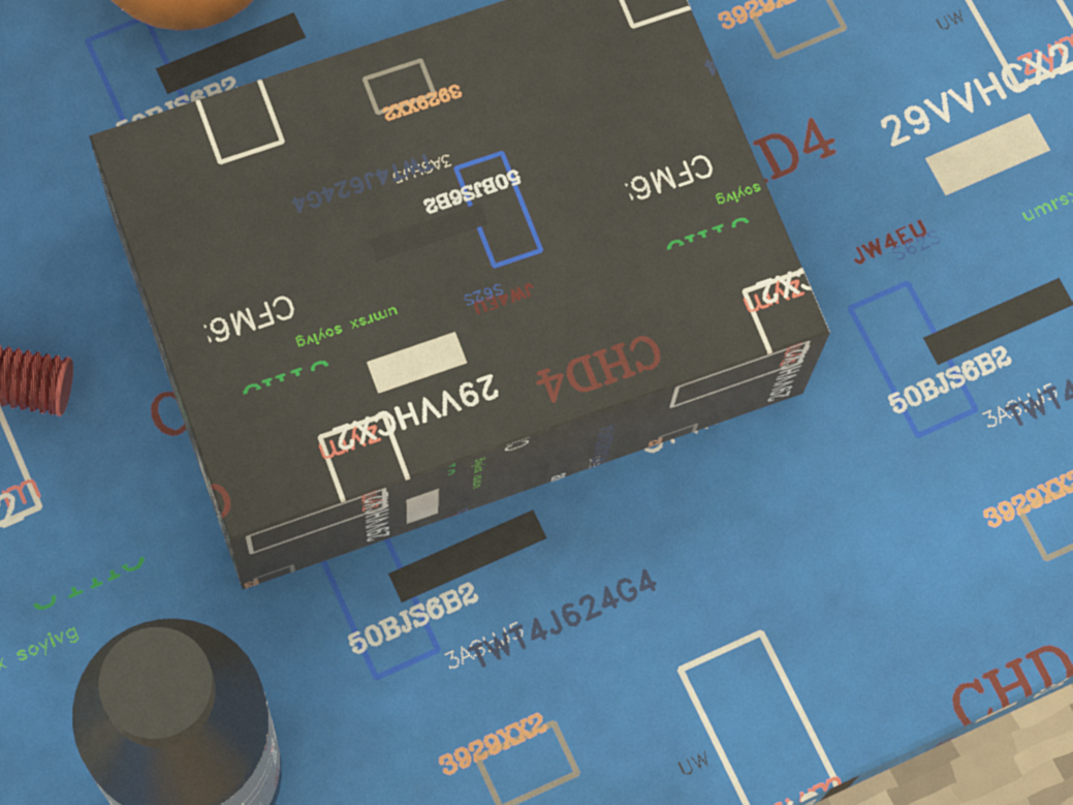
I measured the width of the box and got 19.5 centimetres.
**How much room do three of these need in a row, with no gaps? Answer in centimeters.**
58.5

